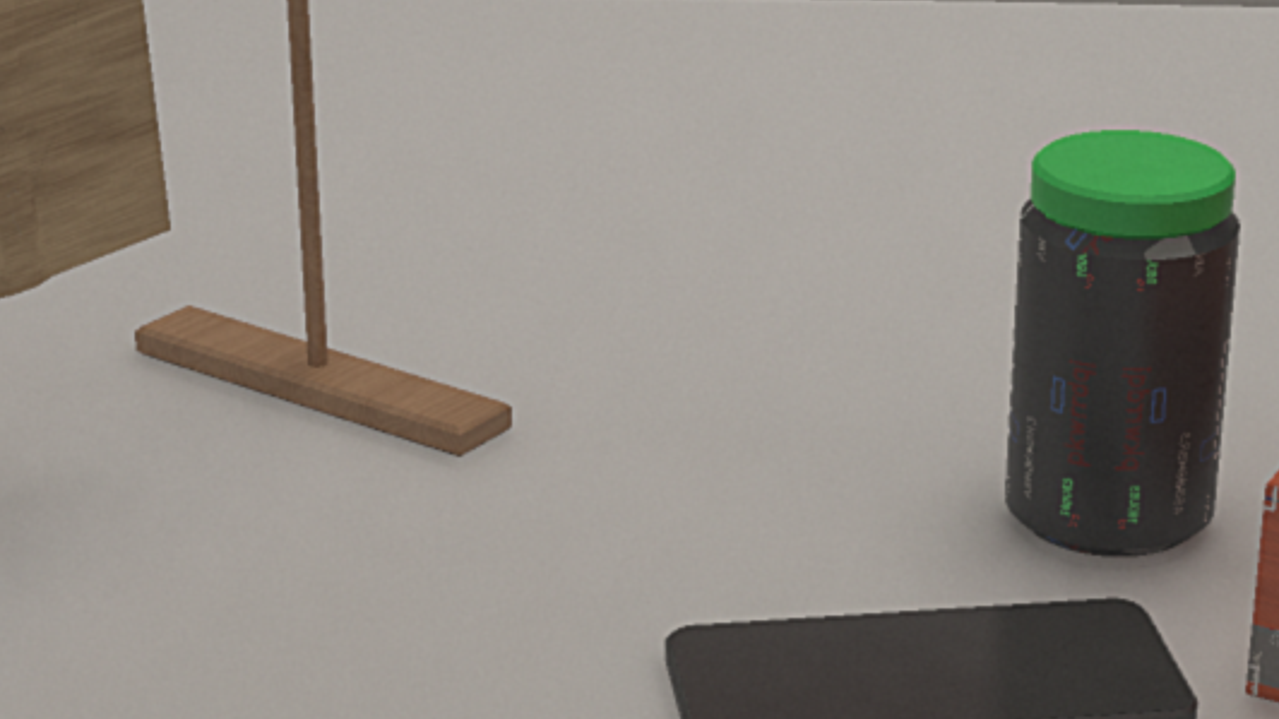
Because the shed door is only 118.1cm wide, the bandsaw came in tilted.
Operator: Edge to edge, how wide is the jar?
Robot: Roughly 7cm
